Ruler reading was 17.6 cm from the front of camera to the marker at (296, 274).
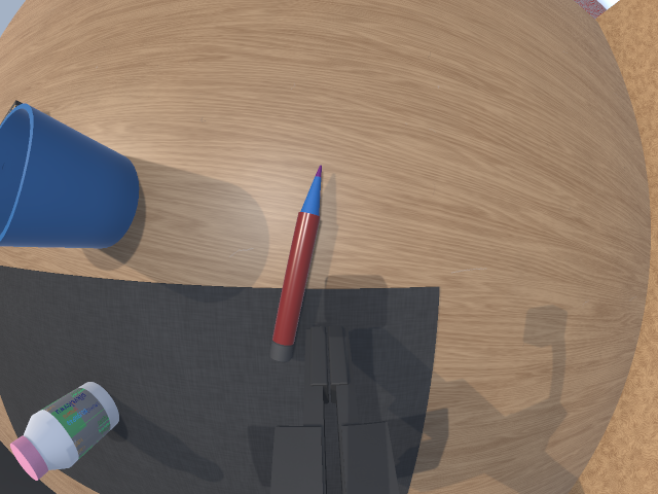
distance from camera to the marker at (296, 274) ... 17.6 cm
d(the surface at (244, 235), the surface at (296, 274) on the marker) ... 5.1 cm
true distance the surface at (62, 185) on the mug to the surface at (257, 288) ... 15.3 cm
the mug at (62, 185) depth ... 9.9 cm
